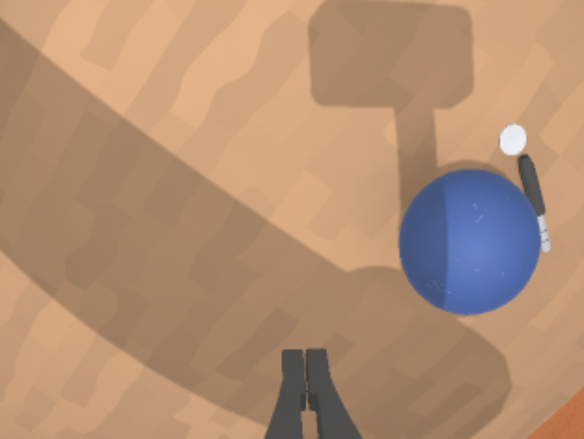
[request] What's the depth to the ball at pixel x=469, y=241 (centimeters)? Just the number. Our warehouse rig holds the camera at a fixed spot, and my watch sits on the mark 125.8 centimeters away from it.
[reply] 18.6
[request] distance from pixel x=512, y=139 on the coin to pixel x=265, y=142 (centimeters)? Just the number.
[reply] 14.1
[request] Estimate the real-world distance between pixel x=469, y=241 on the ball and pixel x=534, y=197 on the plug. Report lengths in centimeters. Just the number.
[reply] 9
